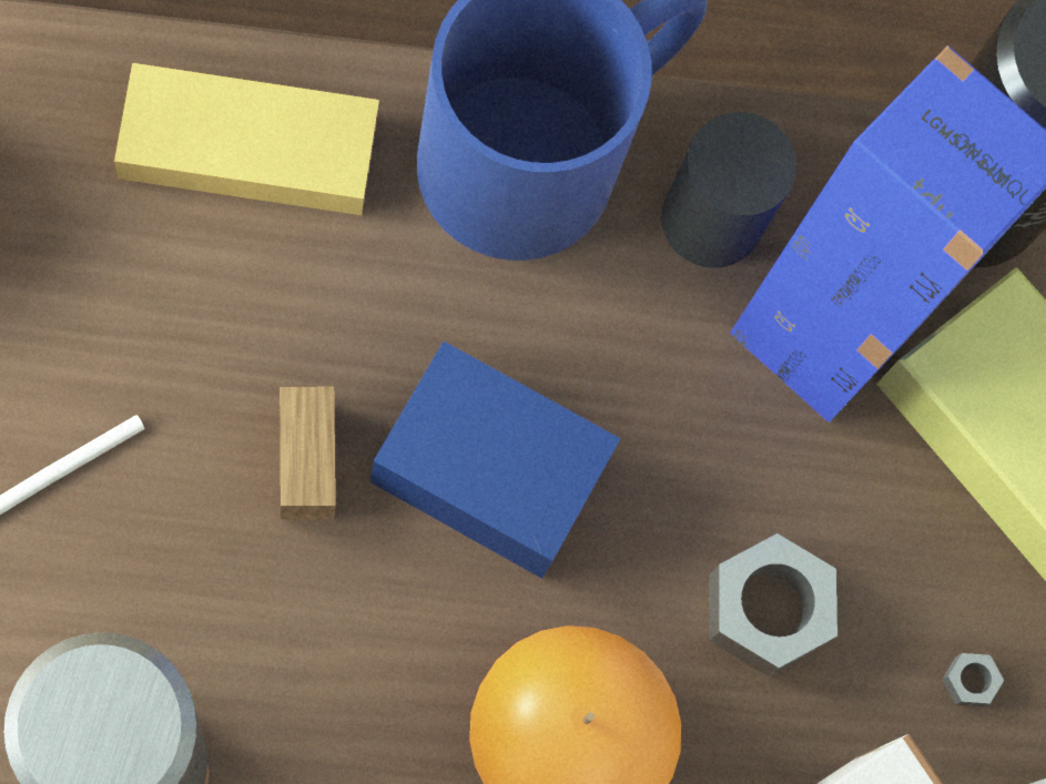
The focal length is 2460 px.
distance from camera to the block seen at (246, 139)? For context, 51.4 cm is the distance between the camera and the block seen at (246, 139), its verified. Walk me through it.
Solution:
Distance = 51.4 cm (from the question)
Answer: 51.4 cm
